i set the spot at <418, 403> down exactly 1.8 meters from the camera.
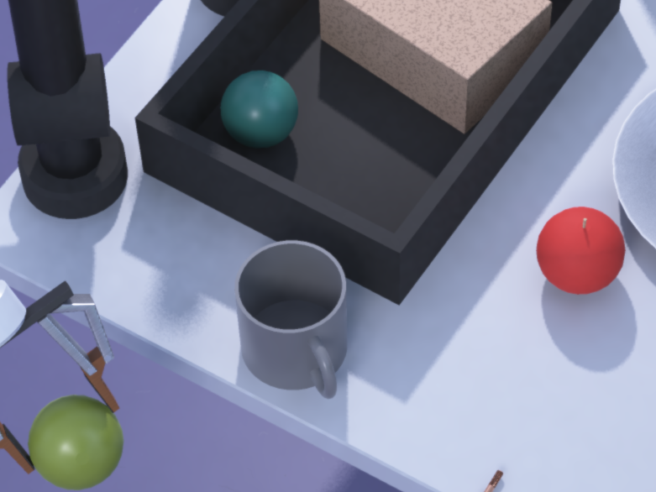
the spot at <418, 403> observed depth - 1.8 meters.
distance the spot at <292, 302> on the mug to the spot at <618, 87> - 0.41 meters.
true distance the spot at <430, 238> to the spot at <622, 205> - 0.19 meters.
